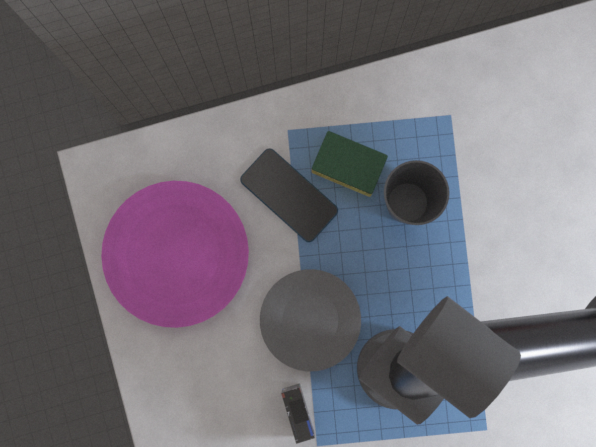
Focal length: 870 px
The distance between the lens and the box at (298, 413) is 118.9 cm.
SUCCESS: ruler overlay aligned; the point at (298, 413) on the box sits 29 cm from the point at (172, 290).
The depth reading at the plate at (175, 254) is 141.7 cm.
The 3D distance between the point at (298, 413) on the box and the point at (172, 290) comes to 29 cm.
